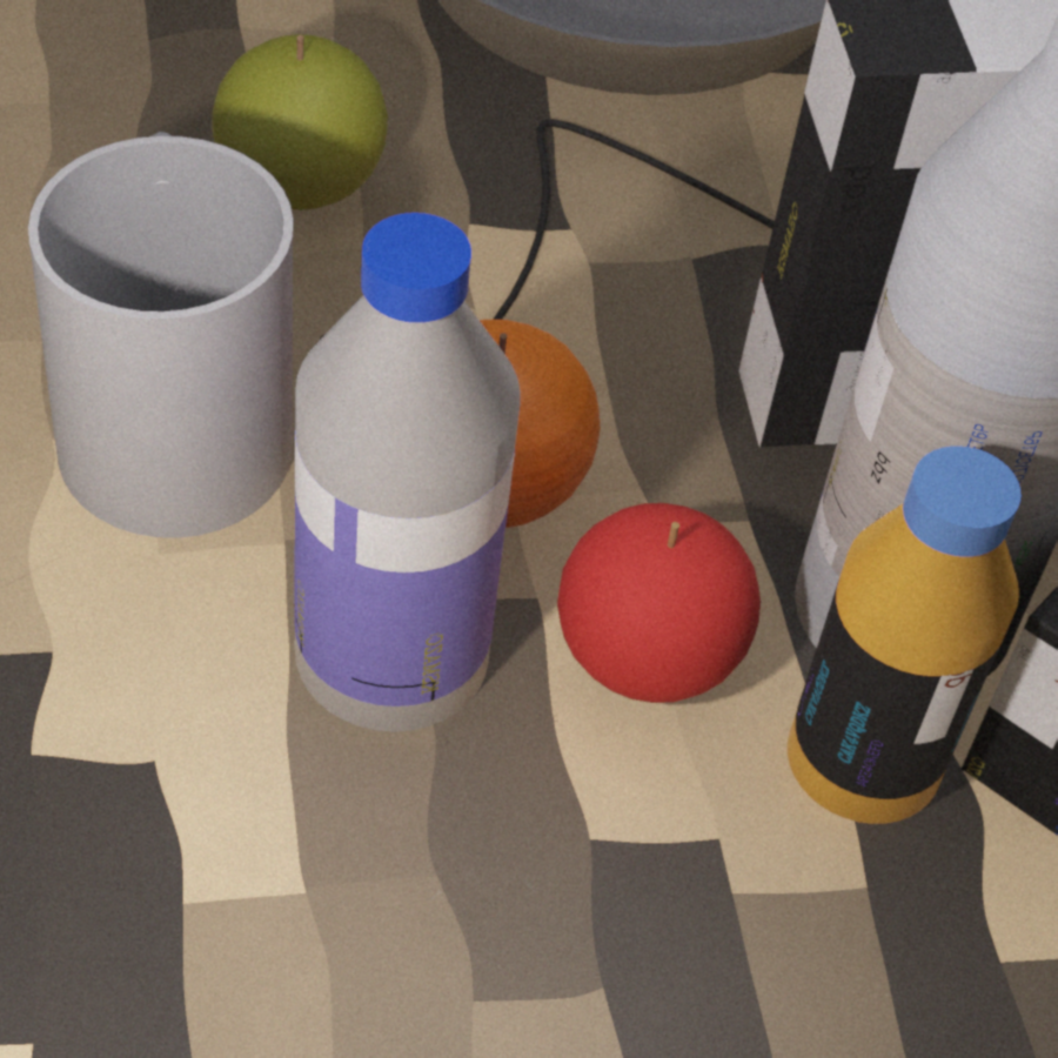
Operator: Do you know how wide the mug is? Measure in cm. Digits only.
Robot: 8.4
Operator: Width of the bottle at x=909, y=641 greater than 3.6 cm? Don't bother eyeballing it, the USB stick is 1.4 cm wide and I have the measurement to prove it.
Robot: yep
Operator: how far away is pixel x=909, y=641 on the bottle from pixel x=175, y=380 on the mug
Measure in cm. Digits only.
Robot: 24.6
